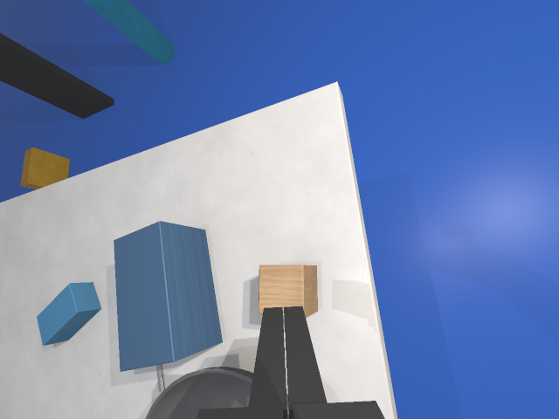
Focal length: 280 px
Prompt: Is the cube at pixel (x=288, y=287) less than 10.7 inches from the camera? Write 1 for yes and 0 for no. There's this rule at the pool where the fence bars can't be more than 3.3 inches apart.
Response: 1

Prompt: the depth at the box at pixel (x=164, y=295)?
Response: 9.6 inches

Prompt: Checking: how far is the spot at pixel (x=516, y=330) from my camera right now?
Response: 31.7 inches

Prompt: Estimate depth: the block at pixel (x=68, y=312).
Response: 13.7 inches

